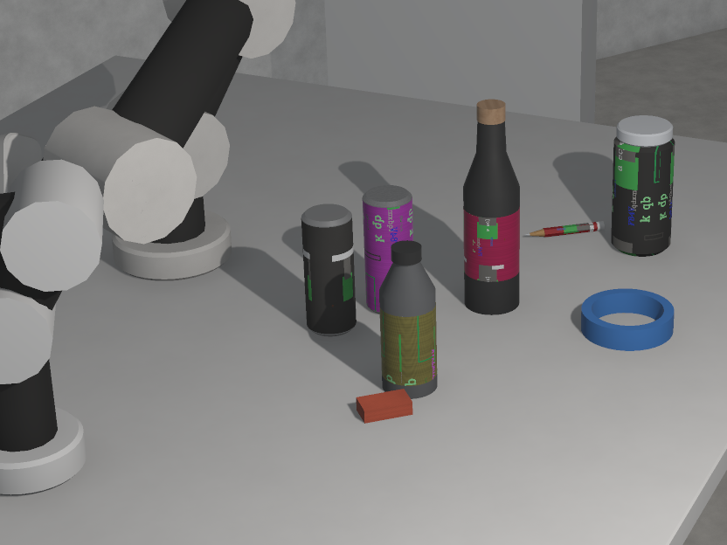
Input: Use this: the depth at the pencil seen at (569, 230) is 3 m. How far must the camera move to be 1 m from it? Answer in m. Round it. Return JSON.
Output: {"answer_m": 2}
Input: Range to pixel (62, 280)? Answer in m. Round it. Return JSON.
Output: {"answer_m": 2.2}
